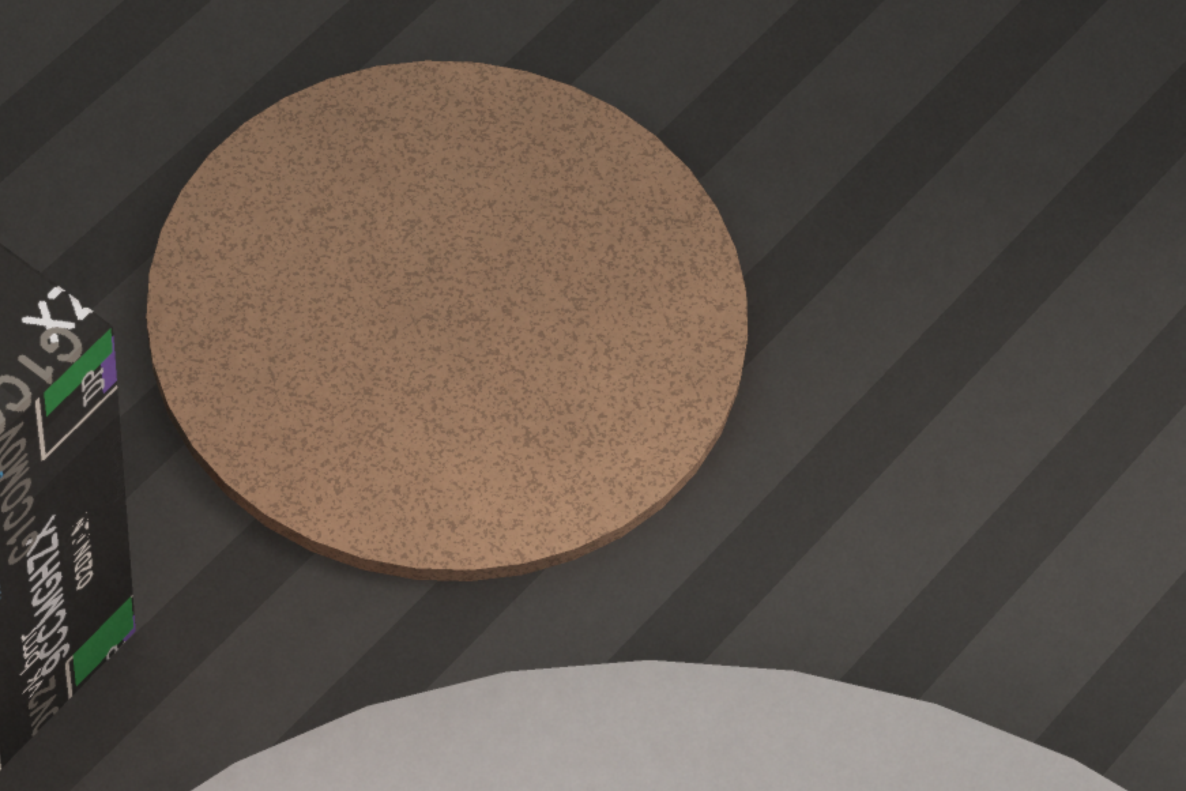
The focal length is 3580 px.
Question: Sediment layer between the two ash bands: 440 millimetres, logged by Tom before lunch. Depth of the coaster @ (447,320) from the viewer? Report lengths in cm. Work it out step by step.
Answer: True span ≈ 10.3 cm
Opposite edges: (147, 321), (746, 321)
Span in the image = 746 − 147 = 599 px
Depth = focal length × true span / span in the image = 3580 × 10.3 / 599 = 61.6 cm
